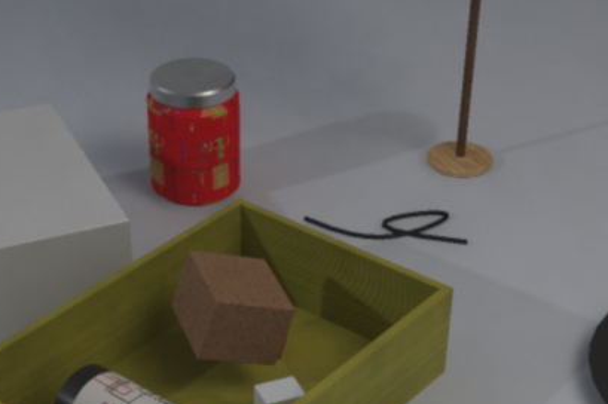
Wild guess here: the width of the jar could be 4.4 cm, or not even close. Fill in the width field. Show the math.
Depth ≈ 117.0 cm
Edges: (149, 133), (238, 130)
Span in the image = √((238 - 149)² + (133 - 130)²) = 89 px
Focal length ≈ 1350 px
Physical span = depth · span in the image / focal length = 117.0 · 89 / 1350 = 7.7 cm
